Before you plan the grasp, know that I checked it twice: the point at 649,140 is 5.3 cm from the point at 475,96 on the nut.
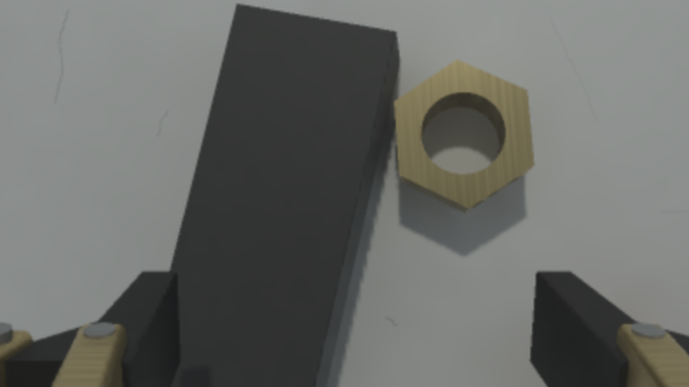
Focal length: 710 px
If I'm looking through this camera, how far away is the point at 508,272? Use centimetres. About 20.7 cm
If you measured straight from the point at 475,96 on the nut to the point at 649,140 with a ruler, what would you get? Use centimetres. 5.3 cm
